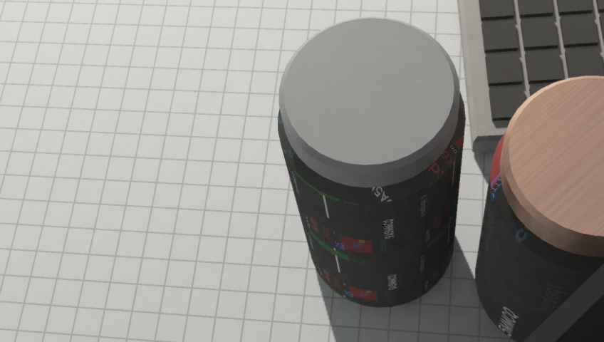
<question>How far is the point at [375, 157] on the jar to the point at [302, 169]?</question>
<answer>1.3 in</answer>
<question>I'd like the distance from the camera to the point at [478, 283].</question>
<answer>16.4 in</answer>
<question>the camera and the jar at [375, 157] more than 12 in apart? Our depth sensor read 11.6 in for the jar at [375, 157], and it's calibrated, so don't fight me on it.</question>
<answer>no</answer>
